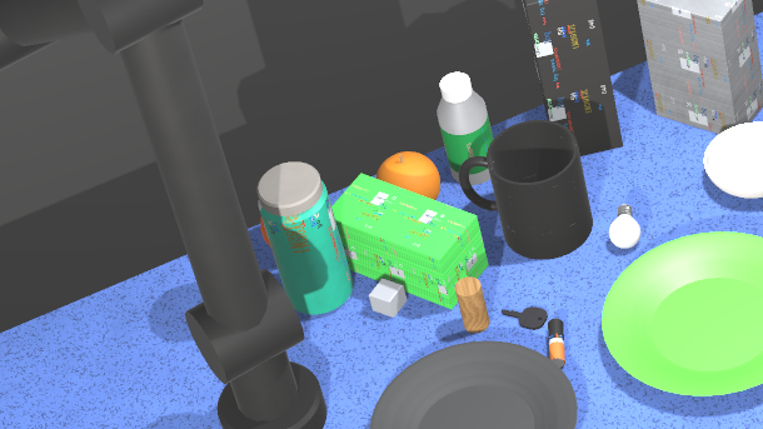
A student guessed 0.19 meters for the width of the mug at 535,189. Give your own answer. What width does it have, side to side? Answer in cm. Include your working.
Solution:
Depth ≈ 282.1 cm
Opposite edges: (496, 136), (582, 243)
Apparent size = √((582 − 496)² + (243 − 136)²) = 137 px
Focal length ≈ 2950 px
Real size = depth × apparent size ÷ focal length = 282.1 × 137 ÷ 2950 = 13.1 cm
